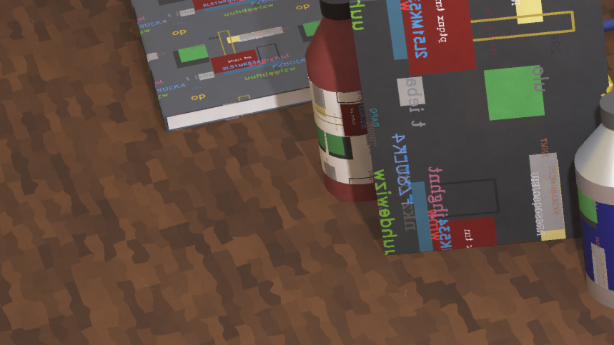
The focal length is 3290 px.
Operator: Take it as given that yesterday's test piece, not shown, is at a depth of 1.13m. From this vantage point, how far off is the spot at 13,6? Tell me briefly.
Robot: The spot at 13,6 is at a depth of 2.6m.
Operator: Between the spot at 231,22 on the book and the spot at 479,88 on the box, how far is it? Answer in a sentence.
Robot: Between the spot at 479,88 on the box and the spot at 231,22 on the book, the distance is 0.38m.
